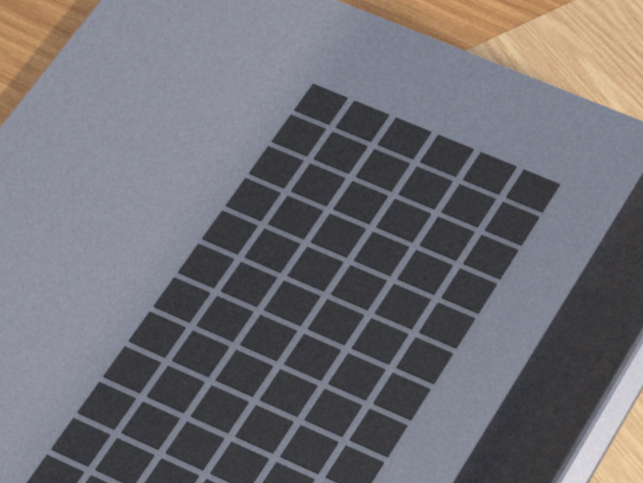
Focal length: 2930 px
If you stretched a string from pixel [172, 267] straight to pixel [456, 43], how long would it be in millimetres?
Roughly 175 mm in a straight line.
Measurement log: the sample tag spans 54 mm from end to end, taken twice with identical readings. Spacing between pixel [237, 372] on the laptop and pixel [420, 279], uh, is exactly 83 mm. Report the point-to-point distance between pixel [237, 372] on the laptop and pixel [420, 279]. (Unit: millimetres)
I get 83 mm.
